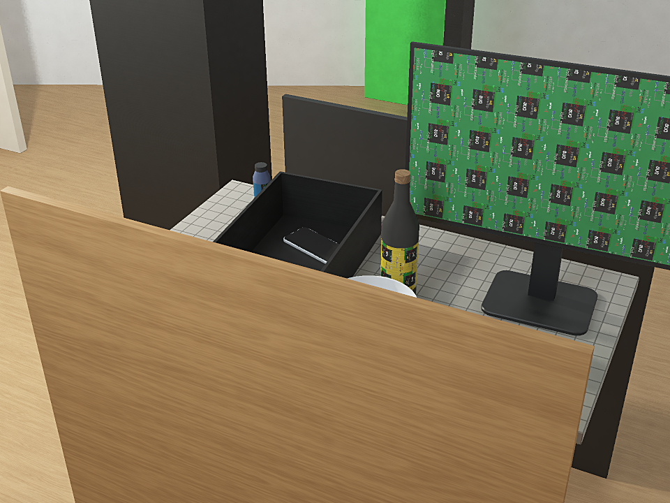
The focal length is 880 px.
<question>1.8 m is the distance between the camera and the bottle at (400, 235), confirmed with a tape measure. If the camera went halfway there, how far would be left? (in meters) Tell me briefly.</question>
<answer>It works out to 0.9 m.</answer>
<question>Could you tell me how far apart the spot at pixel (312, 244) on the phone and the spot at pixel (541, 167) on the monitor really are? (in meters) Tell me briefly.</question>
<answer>I get 0.6 m.</answer>
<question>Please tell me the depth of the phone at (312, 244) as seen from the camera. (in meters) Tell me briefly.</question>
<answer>2.1 m.</answer>
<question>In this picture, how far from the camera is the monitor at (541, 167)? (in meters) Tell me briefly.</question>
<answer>It's 1.7 m away.</answer>
